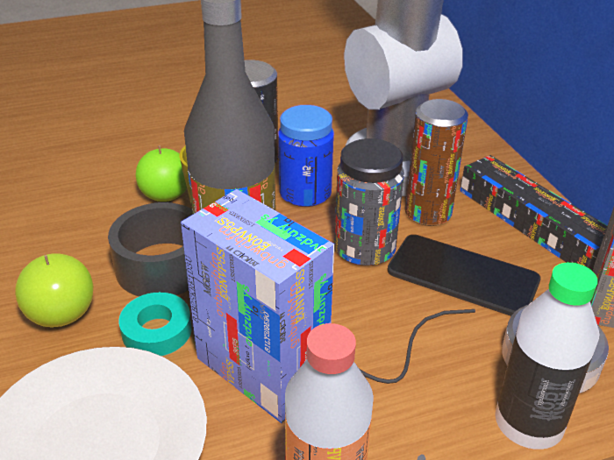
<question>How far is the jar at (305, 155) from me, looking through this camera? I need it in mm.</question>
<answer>791 millimetres</answer>
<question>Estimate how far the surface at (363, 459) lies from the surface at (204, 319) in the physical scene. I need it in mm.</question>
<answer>186 millimetres</answer>
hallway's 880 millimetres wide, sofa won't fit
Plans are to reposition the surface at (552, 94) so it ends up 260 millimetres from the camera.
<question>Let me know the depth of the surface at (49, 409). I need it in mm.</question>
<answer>606 millimetres</answer>
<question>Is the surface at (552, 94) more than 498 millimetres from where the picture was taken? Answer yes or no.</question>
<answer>yes</answer>
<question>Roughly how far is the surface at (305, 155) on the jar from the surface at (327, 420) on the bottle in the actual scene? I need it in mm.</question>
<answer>389 millimetres</answer>
